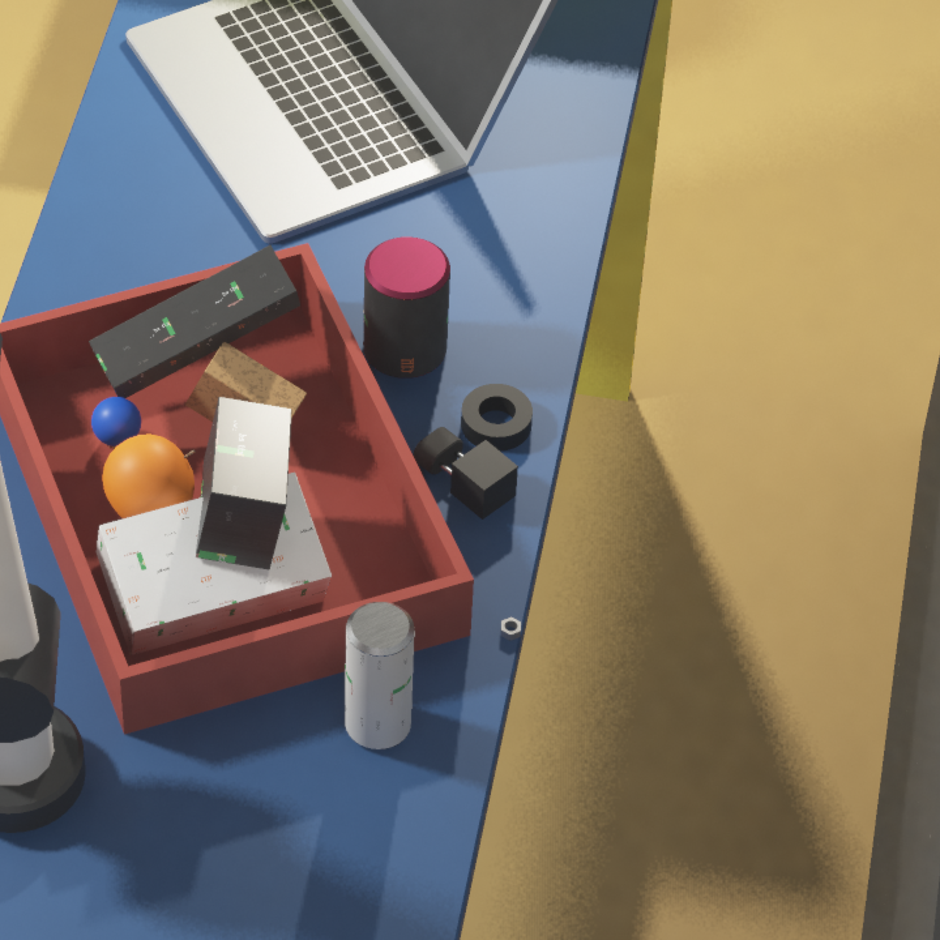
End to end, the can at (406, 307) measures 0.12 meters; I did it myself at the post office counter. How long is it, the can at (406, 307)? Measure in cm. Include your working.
Physical span ≈ 12.0 cm (given)
So the length is 12.0 cm.
